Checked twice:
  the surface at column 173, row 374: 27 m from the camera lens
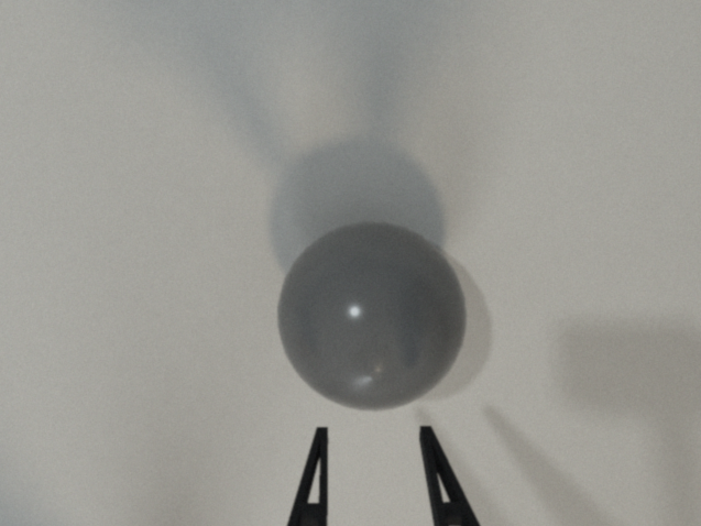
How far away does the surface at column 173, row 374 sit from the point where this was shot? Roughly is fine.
I think there's been a mix-up: it looks like 0.25 m, not 27 m.
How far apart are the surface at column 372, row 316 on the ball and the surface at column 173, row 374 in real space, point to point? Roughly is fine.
Around 0.13 m.
